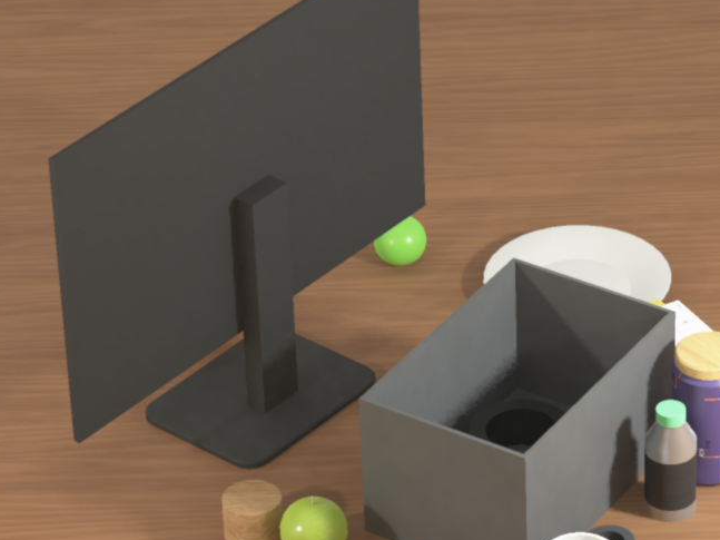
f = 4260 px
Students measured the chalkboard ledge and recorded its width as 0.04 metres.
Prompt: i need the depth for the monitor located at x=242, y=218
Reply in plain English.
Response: Roughly 4.49 metres from the viewpoint.

